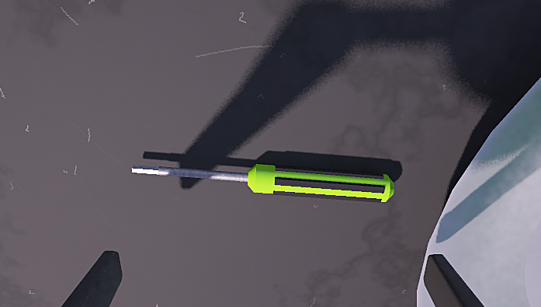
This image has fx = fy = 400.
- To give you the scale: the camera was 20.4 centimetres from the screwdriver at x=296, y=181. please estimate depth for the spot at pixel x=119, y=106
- ~20.1 centimetres
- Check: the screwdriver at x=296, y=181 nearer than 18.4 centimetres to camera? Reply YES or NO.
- NO
